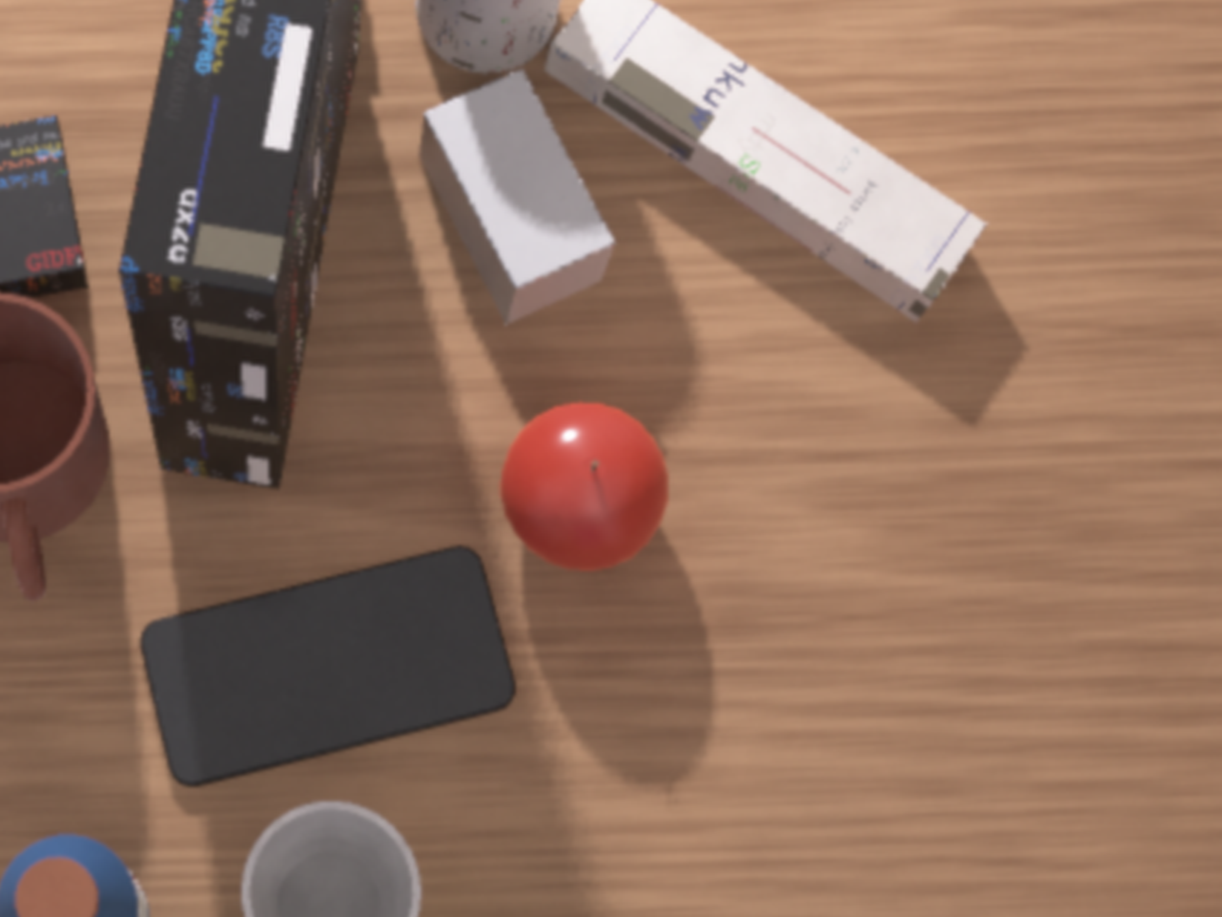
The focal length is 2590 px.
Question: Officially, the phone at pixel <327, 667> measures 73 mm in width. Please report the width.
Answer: 73 mm

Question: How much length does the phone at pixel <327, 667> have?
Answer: 154 mm

